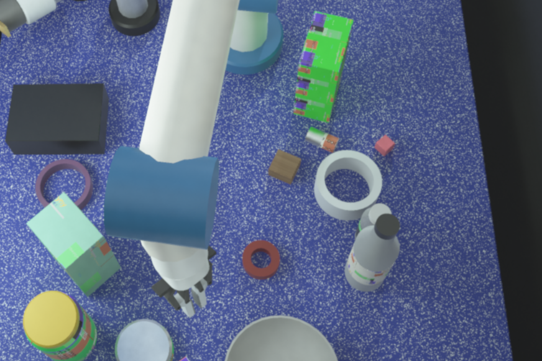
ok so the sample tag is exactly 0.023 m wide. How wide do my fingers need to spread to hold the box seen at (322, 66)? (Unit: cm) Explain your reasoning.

Depth ≈ 116.9 cm
Edge pixels: (299, 61), (342, 71)
Size in pixels = √((342 − 299)² + (71 − 61)²) = 44 px
Focal length ≈ 780 px
True size = depth × size in pixels / focal length = 116.9 × 44 / 780 = 6.6 cm
